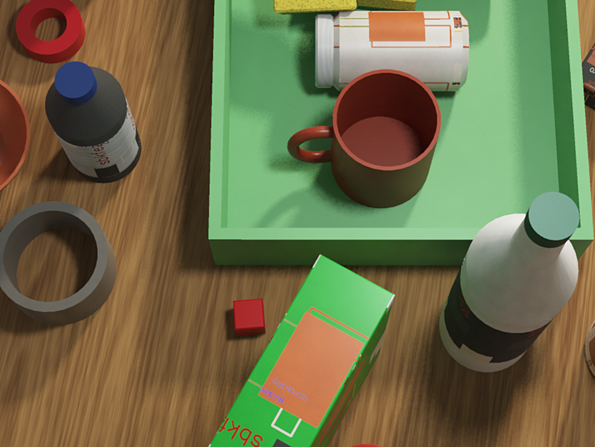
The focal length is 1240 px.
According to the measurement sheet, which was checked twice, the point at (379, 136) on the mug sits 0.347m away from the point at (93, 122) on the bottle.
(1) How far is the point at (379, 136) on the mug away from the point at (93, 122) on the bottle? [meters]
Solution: 0.347m.
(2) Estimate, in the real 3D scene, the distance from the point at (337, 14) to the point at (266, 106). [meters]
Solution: 0.14m.
